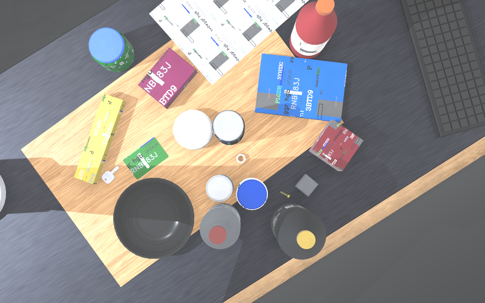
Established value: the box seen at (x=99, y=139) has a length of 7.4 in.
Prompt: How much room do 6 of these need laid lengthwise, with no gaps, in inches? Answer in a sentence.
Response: That would be 44.4 in.

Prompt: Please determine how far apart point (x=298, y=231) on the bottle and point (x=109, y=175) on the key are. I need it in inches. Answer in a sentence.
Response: It comes to 19 in.

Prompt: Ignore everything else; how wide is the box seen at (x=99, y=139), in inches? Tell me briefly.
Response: 1.9 in

